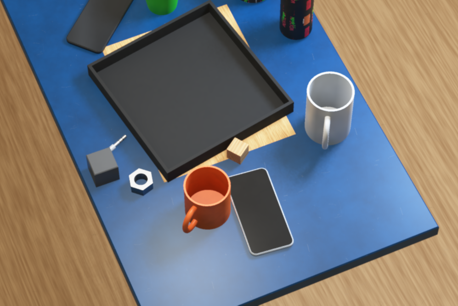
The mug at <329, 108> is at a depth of 9 ft.
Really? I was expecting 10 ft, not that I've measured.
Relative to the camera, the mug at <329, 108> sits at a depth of 9 ft.
